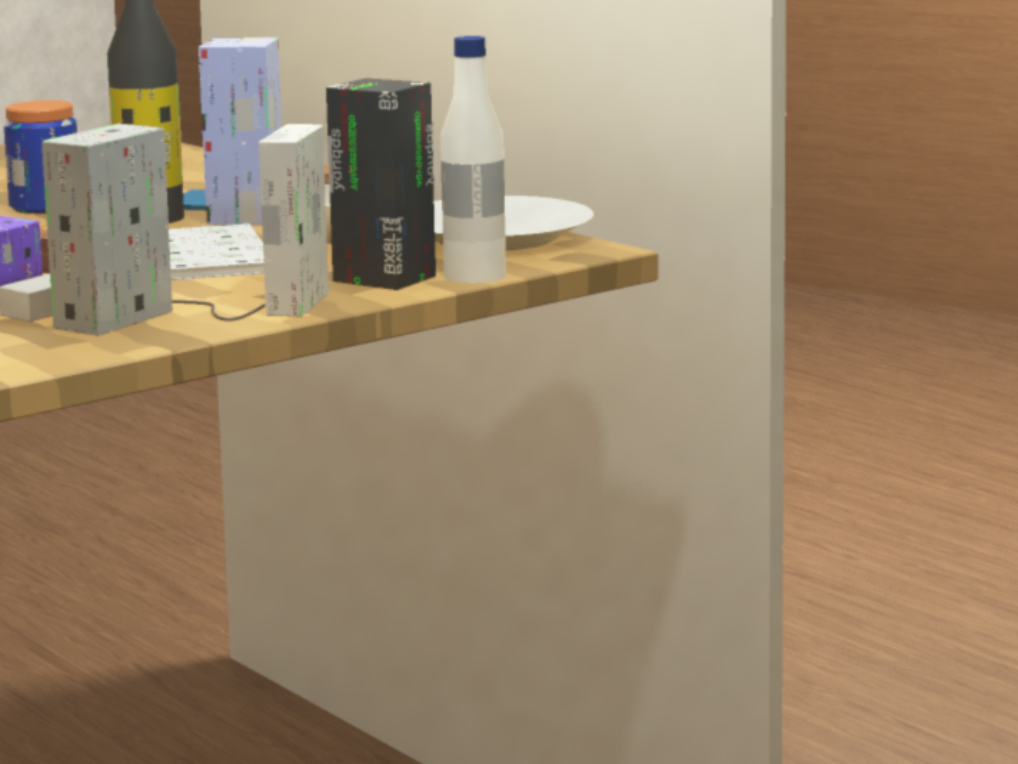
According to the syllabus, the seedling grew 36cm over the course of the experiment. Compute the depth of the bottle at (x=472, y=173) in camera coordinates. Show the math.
Actual size ≈ 5.8 cm
Opposite edges: (440, 160), (502, 158)
Size in the image = sqrt((502 - 440)^2 + (160 - 158)^2) = 62 px
Focal length ≈ 2340 px
Depth = focal length * actual size / size in the image = 2340 * 5.8 / 62 = 218.9 cm
